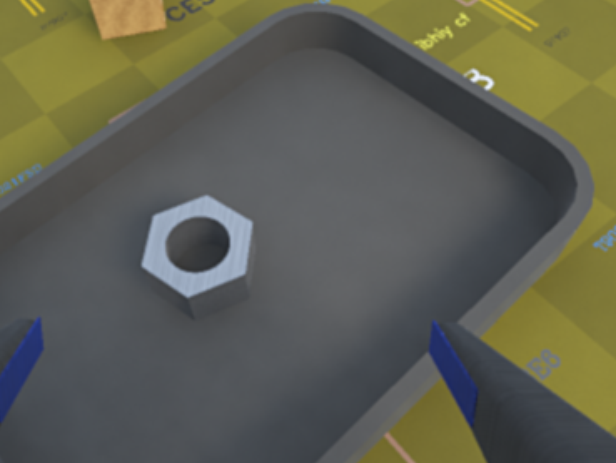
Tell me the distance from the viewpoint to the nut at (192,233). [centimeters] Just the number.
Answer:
20.9
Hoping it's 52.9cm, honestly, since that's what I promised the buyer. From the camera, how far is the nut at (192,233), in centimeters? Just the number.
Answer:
20.9
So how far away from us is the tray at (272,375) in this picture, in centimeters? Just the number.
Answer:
19.2
